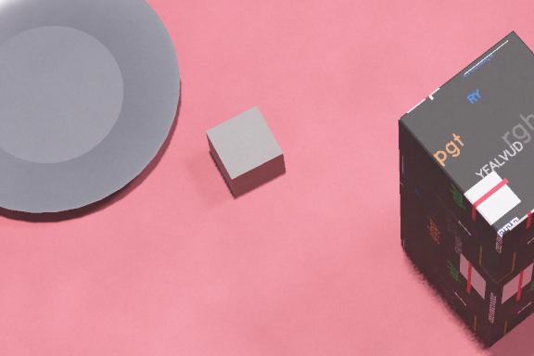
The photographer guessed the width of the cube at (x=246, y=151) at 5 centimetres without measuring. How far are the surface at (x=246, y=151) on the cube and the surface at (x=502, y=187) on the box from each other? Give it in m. My estimate is 0.222m.
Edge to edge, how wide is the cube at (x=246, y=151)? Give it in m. Maybe 0.033m.
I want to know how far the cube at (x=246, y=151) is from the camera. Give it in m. Estimated at 1.317m.
